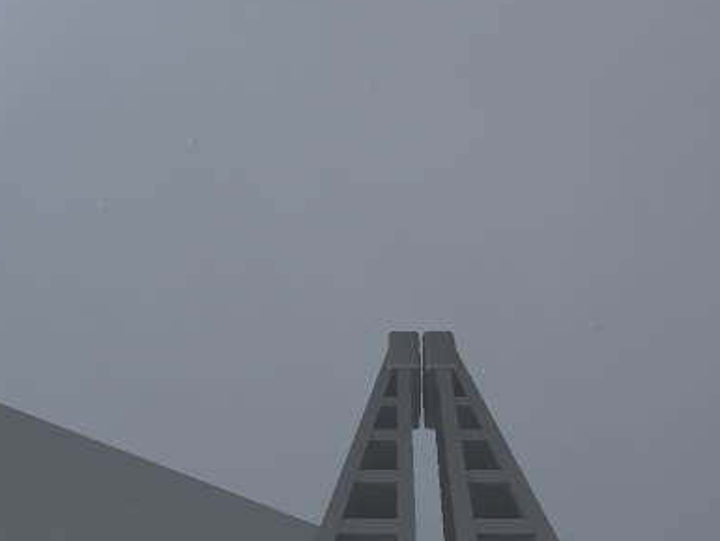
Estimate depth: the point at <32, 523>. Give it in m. around 0.435m
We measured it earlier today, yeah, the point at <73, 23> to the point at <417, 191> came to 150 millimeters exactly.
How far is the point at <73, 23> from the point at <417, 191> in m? 0.15m
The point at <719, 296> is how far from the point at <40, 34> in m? around 0.302m
